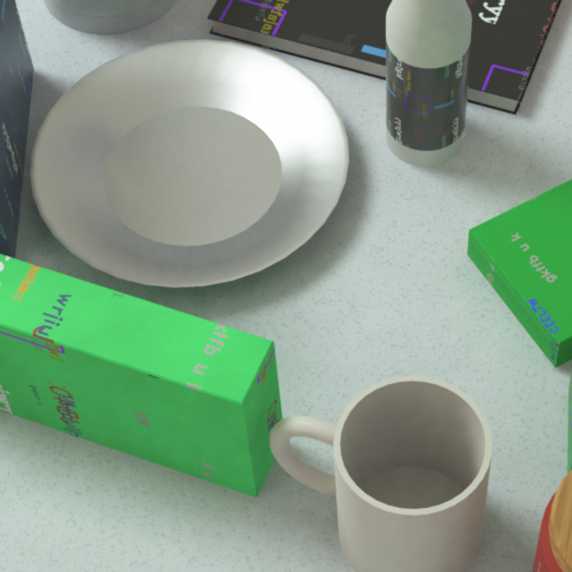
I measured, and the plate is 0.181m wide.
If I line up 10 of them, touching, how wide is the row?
Going by the figure you gave, it's 1.81m.
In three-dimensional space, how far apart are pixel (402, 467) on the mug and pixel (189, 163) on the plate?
0.235m
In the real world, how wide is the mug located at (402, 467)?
0.089m
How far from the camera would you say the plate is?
0.92m from the camera.
